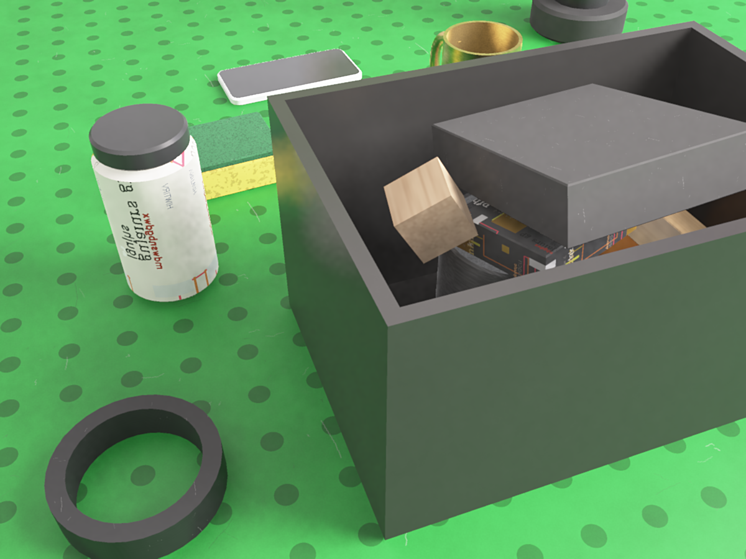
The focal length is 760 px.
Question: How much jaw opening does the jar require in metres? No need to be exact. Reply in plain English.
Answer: 0.07 metres, roughly.

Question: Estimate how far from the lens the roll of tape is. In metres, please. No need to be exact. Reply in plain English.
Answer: Maybe 0.46 metres.

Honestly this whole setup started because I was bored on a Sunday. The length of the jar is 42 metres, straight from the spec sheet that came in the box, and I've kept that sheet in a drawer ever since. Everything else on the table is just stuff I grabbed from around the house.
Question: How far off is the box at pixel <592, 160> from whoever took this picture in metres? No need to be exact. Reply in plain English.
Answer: Depth: 0.37 metres.

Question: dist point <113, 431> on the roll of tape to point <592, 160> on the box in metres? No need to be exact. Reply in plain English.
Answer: About 0.32 metres apart.

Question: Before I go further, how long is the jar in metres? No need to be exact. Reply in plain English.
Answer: About 0.14 metres, going by the photo. Is 42 metres a typo?

